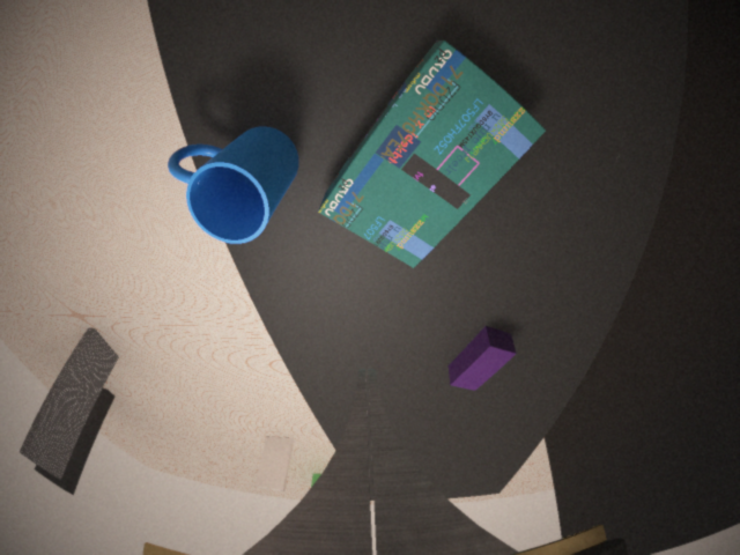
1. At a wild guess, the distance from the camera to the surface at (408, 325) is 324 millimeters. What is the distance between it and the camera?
420 millimeters
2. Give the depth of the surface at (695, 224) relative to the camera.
391 millimeters
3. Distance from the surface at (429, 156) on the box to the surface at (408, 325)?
236 millimeters
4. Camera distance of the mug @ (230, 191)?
276 millimeters
